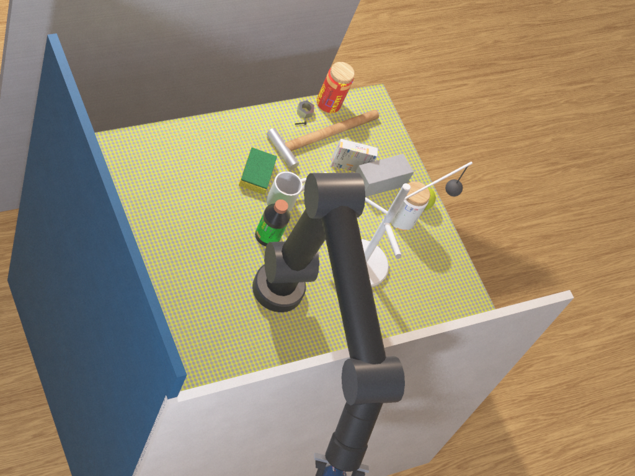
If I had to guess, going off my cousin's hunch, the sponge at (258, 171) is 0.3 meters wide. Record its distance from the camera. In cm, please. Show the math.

Actual size ≈ 6.5 cm
Endpoints: (245, 166), (271, 175)
Size in pixels = √((271 - 245)² + (175 - 166)²) = 28 px
Focal length ≈ 1350 px
Depth = focal length · actual size / size in pixels = 1350 · 6.5 / 28 = 313.4 cm
